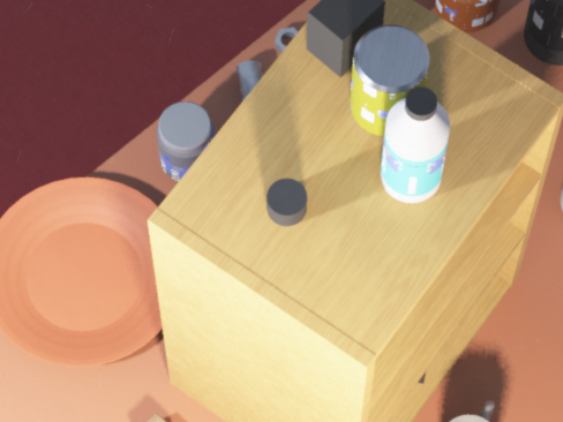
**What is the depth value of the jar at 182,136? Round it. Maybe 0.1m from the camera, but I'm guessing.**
approximately 2.7m

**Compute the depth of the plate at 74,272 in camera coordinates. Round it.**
approximately 2.8m

